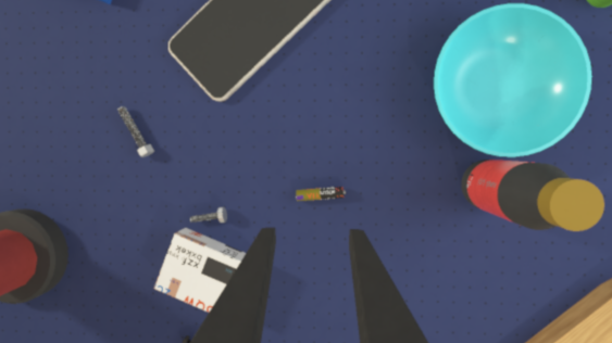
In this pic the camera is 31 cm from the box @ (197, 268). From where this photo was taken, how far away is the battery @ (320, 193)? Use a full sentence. The distance between the lens and the battery @ (320, 193) is 31.2 cm.
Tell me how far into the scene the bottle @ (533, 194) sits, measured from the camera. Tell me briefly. Measured from the camera, the bottle @ (533, 194) is 21.4 cm away.
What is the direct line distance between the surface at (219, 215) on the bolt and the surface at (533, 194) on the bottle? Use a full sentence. Measured point to point, the surface at (219, 215) on the bolt and the surface at (533, 194) on the bottle are 23.2 cm apart.
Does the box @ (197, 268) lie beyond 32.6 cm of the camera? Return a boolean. false
